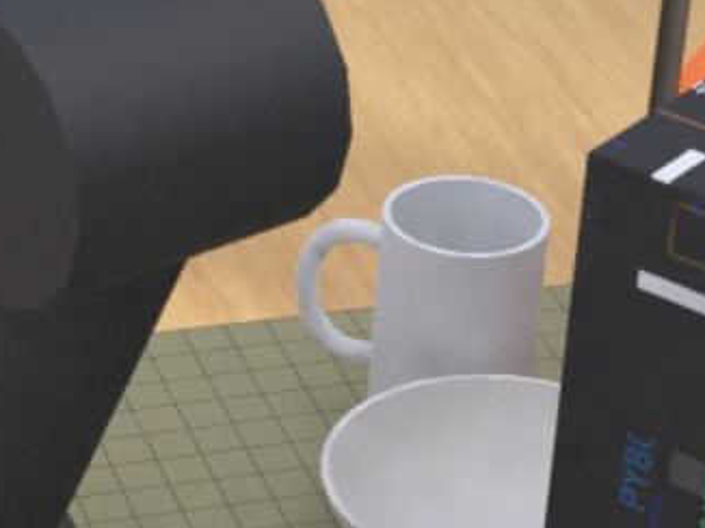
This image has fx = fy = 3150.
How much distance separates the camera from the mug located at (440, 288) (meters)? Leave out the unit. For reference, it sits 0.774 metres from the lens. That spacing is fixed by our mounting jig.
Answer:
0.774
